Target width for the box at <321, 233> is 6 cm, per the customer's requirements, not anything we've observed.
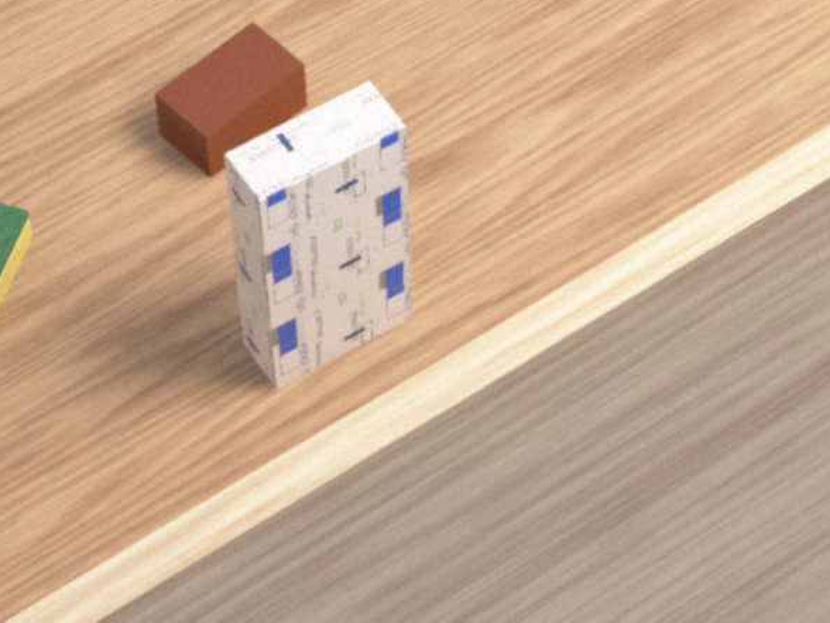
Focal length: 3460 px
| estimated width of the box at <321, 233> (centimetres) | 10 |
